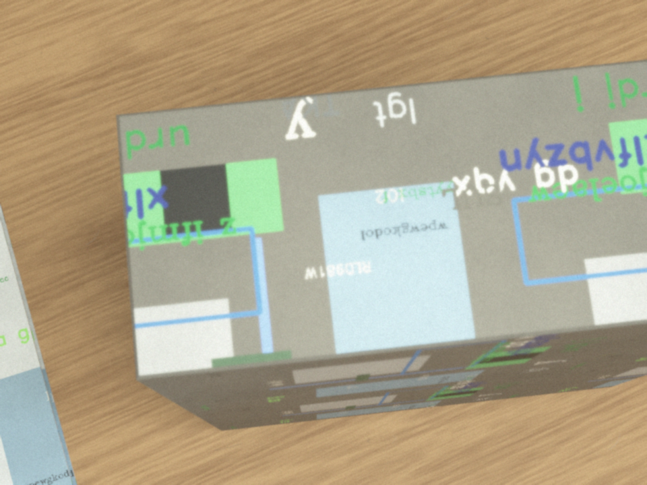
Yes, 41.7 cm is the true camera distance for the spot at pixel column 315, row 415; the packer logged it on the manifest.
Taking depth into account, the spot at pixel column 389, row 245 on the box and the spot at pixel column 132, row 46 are 27 cm apart.
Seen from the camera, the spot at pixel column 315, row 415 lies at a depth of 41.7 cm.
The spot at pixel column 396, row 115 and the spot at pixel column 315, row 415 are 19.5 cm apart.
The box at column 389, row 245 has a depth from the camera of 24 cm.
